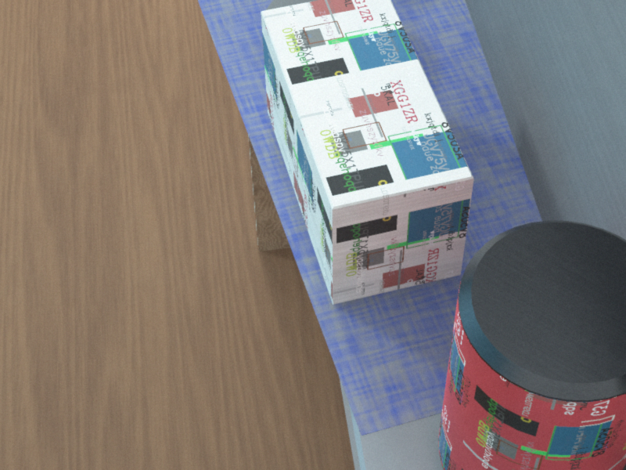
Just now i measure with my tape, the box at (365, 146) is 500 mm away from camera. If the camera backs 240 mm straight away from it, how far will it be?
740 mm
